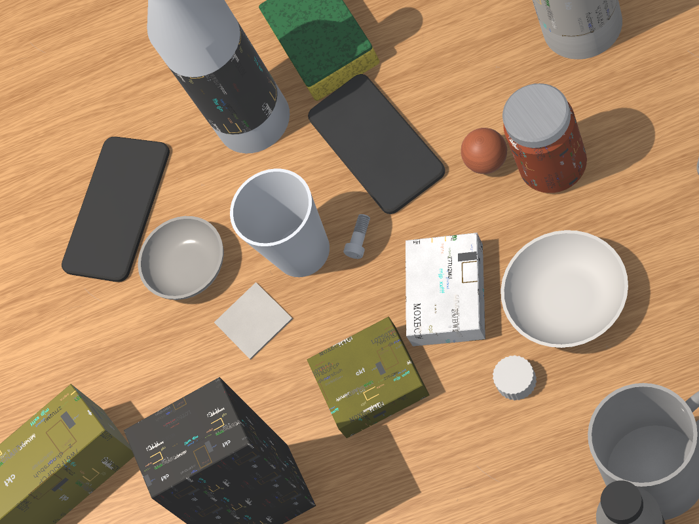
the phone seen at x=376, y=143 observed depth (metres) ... 1.53
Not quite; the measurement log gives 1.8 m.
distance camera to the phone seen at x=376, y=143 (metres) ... 1.8
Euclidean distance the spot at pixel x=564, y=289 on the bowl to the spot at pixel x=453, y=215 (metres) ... 0.16
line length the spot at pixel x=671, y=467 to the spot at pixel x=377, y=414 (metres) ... 0.3
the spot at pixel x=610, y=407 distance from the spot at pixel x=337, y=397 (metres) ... 0.3
